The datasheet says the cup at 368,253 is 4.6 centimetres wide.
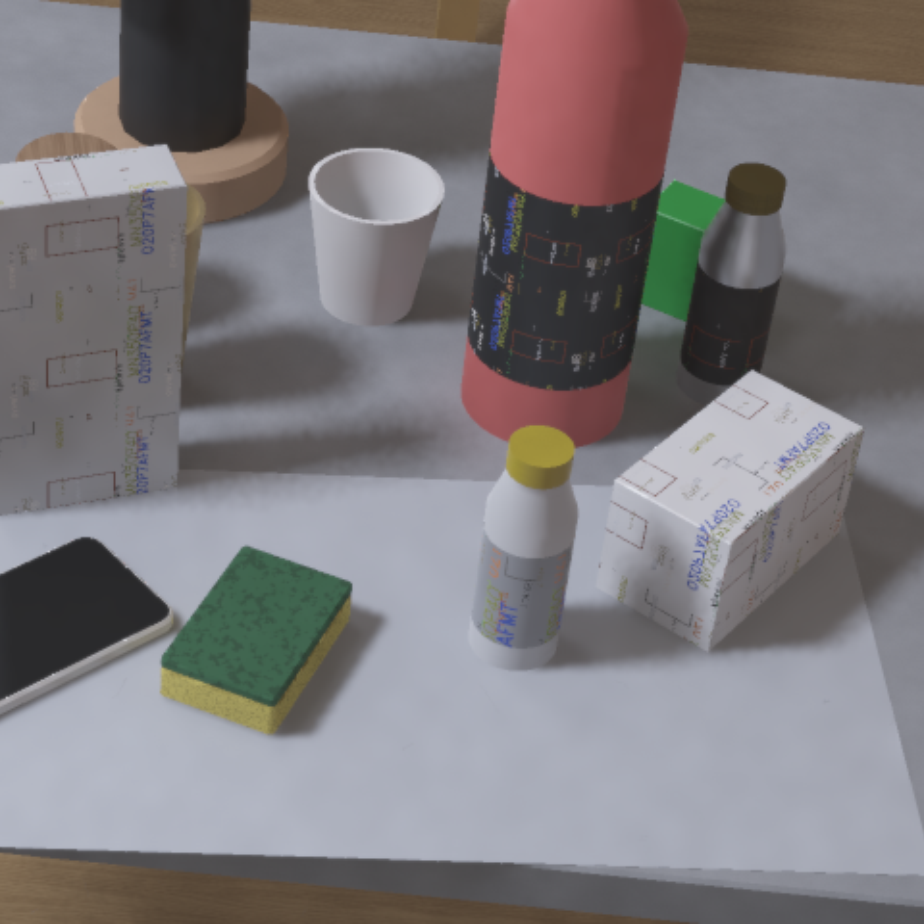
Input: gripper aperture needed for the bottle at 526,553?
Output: About 2.9 centimetres
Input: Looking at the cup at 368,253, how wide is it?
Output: 4.6 centimetres
